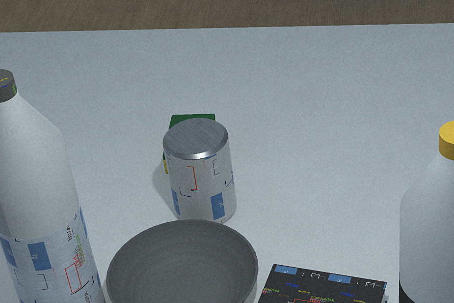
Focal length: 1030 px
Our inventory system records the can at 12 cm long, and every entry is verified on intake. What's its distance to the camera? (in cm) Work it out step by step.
Real size = 12.0 cm (from the question)
Opposite edges: (192, 118), (205, 220)
Apparent size = √((205 - 192)² + (220 - 118)²) = 103 px
Distance from the camera = focal length × real size / apparent size = 1030 × 12.0 / 103 = 120.0 cm
